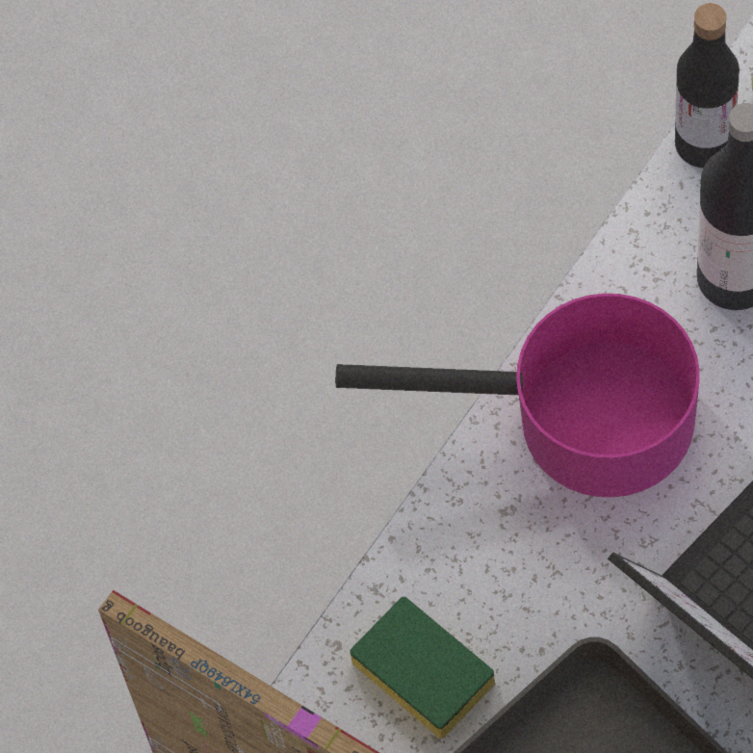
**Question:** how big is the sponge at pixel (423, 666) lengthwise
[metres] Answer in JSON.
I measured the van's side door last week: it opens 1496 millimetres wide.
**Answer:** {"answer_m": 0.12}

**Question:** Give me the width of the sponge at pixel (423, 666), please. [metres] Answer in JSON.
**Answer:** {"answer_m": 0.08}

